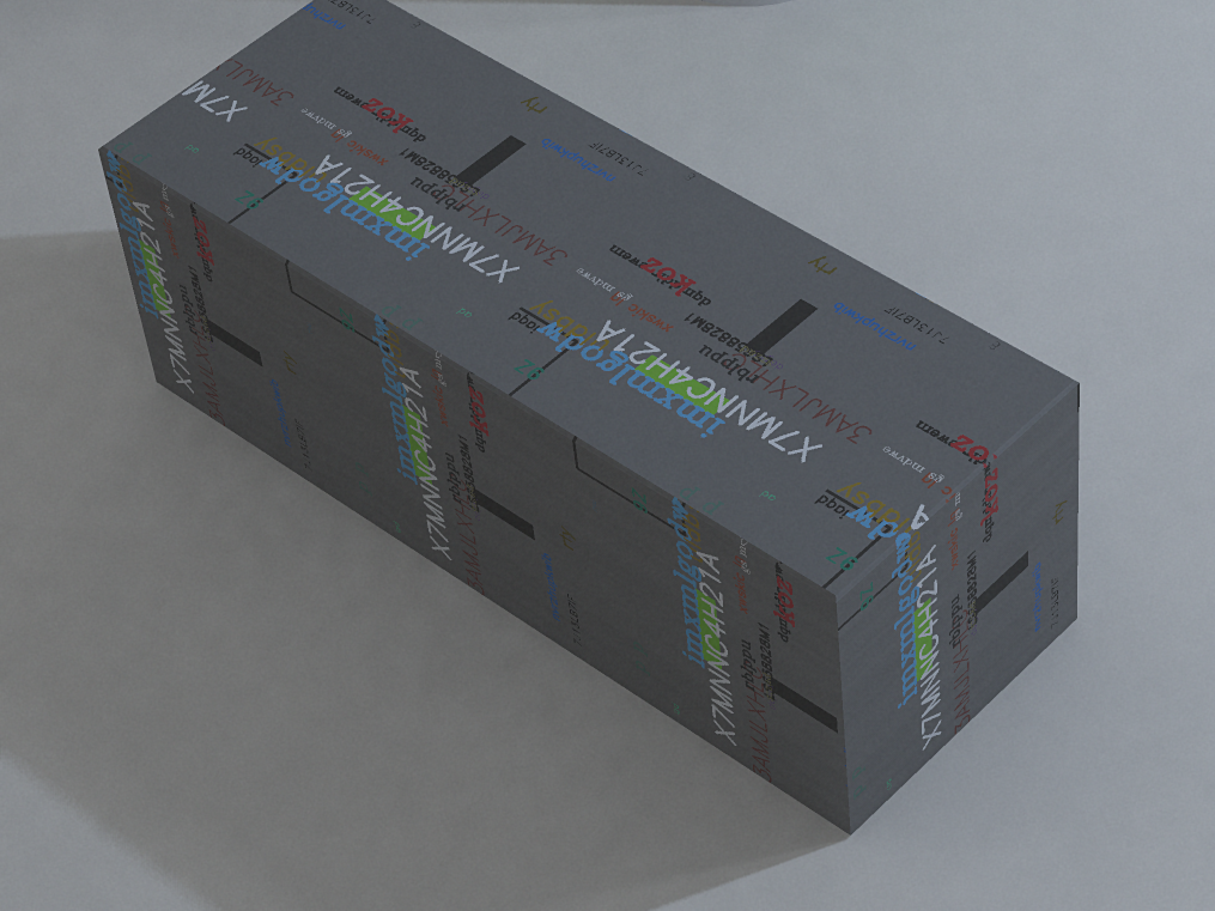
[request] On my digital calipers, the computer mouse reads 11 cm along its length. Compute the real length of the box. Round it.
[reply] 22 cm.
